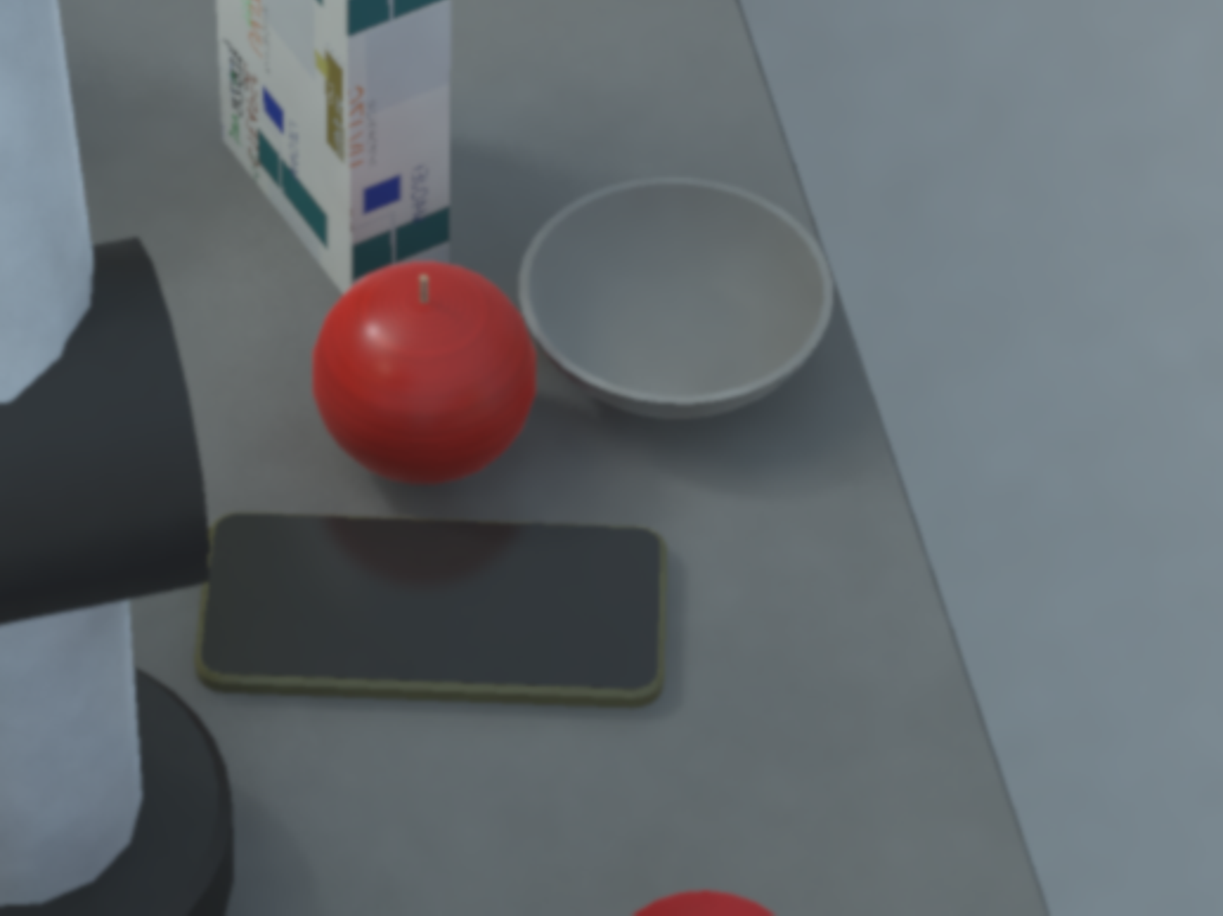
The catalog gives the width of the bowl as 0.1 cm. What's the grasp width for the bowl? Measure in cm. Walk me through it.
0.1 cm can't be right, so I'll go by the picture.
Depth ≈ 162.7 cm
Edge pixels: (521, 298), (831, 298)
Apparent span = 831 − 521 = 310 px
Focal length ≈ 5010 px
True span = depth × apparent span / focal length = 162.7 × 310 / 5010 = 10.1 cm
